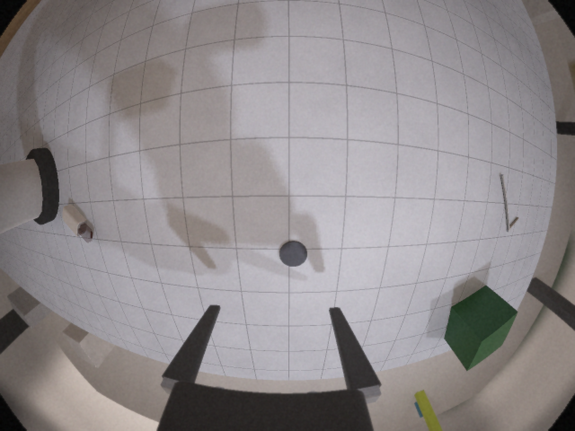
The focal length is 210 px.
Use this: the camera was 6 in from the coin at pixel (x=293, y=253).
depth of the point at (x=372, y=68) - 5 in
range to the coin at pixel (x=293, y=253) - 6 in
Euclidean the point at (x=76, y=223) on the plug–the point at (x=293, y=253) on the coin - 9 in
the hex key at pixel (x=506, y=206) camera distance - 6 in
